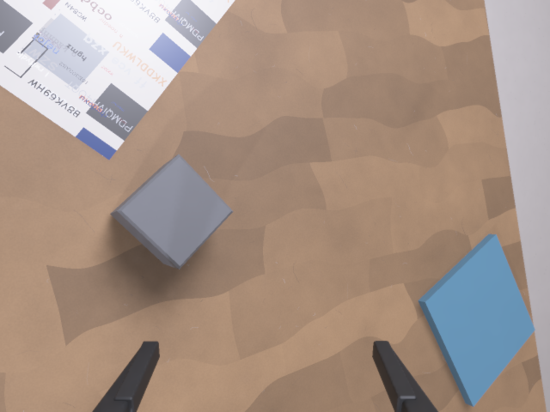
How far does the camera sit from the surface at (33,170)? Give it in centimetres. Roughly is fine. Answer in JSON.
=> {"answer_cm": 18}
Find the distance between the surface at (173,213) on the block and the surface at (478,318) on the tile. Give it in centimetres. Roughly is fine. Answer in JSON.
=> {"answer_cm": 25}
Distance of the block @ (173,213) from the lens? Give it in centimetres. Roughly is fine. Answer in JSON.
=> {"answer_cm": 17}
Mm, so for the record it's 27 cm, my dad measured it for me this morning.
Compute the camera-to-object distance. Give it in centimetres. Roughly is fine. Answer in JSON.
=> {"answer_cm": 27}
